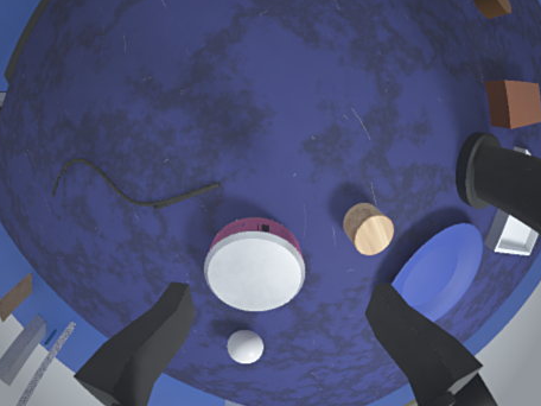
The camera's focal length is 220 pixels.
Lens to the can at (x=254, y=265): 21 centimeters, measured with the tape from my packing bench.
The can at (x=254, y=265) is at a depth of 21 centimeters.
